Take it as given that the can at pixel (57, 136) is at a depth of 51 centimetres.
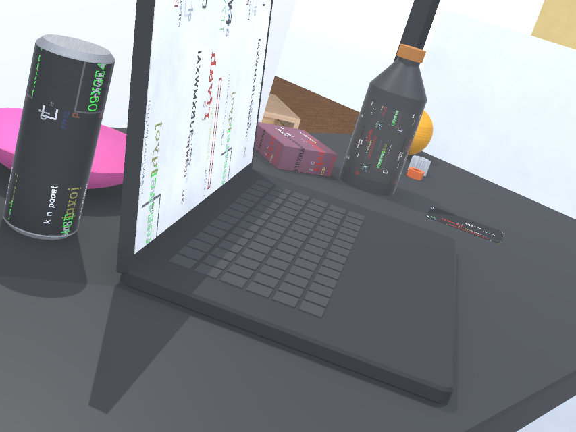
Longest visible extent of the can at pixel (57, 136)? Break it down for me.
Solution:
Distance = 51.0 cm (as stated)
Edge pixels: (38, 237), (77, 39)
Size in the image = √((77 - 38)² + (237 - 39)²) = 202 px
Focal length ≈ 800 px
True size = distance × size in the image / focal length = 51.0 × 202 / 800 = 12.9 cm
